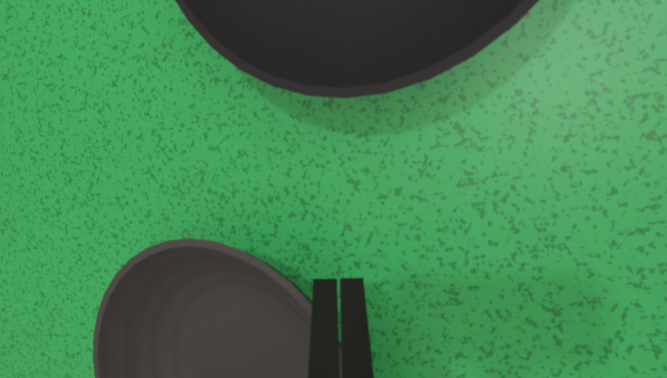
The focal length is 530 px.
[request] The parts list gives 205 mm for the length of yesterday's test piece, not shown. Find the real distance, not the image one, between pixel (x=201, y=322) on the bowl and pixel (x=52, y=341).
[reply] about 112 mm
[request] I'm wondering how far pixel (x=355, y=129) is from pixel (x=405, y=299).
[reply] about 65 mm
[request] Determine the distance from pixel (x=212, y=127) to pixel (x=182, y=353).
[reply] about 103 mm
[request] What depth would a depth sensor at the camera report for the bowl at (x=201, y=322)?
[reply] about 233 mm
